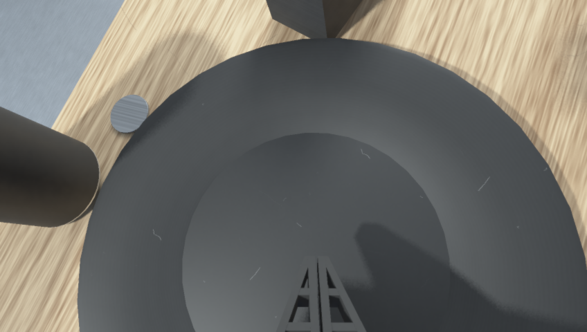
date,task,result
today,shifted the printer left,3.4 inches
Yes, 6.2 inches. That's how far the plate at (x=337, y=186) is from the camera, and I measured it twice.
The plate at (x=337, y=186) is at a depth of 6.2 inches.
